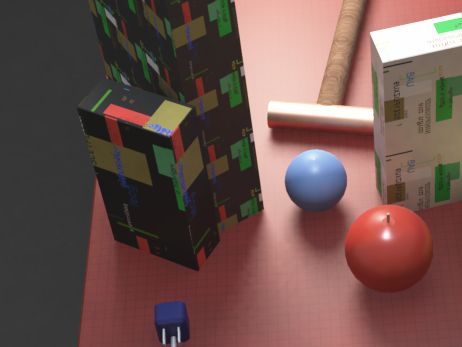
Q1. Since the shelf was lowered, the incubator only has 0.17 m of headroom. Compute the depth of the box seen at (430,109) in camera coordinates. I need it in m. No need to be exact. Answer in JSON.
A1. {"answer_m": 1.04}

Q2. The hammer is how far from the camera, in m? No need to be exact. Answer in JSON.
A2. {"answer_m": 1.21}

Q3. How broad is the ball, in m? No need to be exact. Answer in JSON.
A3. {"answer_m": 0.06}

